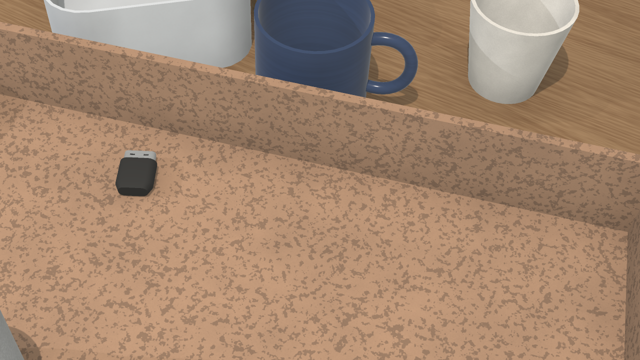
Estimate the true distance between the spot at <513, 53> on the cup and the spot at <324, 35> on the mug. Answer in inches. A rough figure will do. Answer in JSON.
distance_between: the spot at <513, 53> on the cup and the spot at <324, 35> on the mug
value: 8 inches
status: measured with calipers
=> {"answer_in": 8}
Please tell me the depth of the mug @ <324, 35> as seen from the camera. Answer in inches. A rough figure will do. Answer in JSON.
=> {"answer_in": 36}
